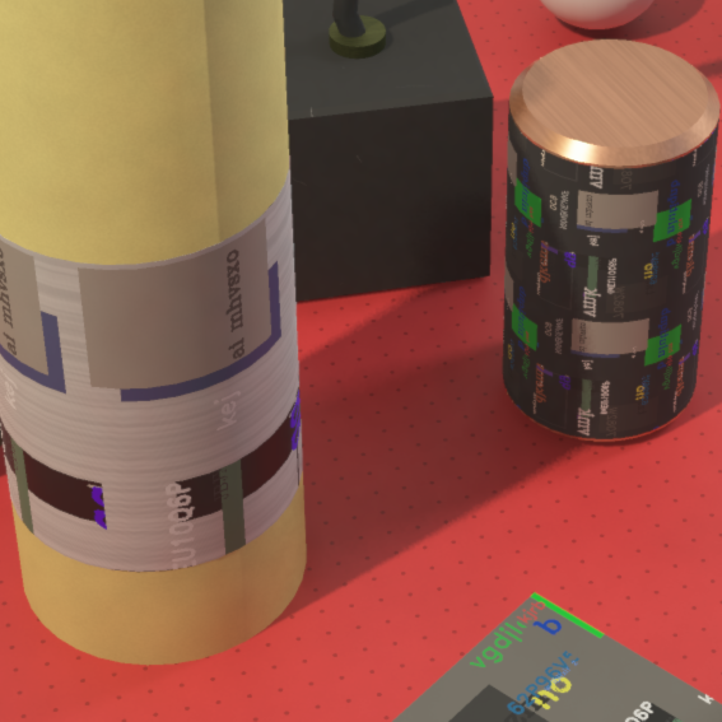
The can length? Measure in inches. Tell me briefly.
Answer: close to 5.2 inches
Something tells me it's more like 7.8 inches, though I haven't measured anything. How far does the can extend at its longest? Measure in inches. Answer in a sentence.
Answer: It's about 5.2 inches long.
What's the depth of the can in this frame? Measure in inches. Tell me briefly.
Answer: About 31.1 inches.
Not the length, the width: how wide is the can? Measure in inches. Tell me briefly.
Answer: 2.5 inches, roughly.
